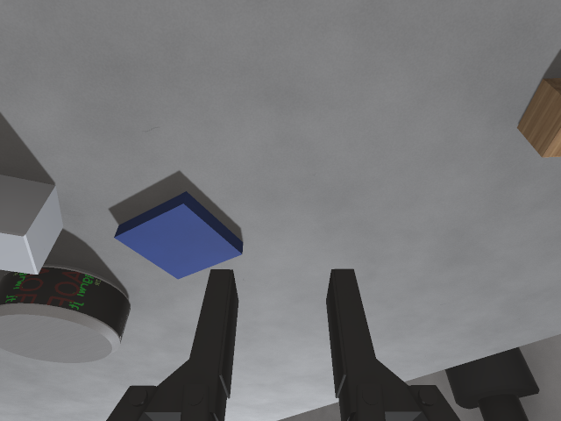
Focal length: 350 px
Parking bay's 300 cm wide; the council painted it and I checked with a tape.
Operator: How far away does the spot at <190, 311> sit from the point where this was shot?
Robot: Approximately 27.9 cm.
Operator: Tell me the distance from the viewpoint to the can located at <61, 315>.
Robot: Approximately 20.9 cm.
